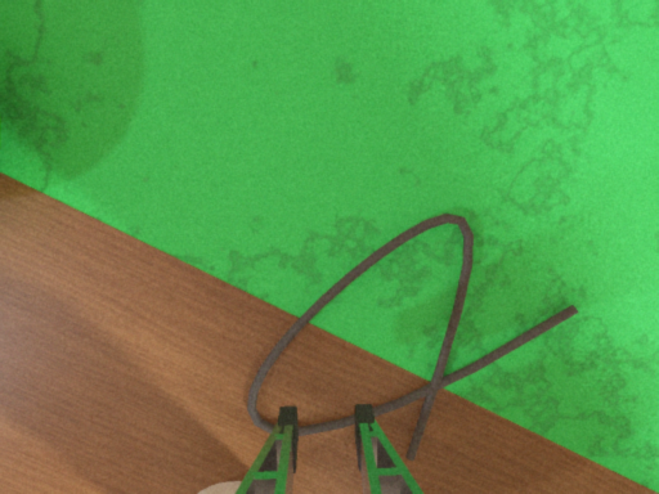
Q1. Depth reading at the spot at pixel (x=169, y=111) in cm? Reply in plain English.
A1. Estimated at 17 centimetres.

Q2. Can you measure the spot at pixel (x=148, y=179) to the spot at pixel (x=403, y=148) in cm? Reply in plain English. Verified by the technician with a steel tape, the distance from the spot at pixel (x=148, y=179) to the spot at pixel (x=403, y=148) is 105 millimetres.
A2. It's 10.5 centimetres.

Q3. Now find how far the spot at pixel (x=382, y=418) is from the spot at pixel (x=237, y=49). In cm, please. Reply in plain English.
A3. 17.3 centimetres

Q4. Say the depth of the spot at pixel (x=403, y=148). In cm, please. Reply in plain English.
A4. 18.4 centimetres from the camera.

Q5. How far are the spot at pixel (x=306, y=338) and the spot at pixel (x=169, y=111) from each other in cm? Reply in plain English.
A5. Straight line: 11.2 centimetres.

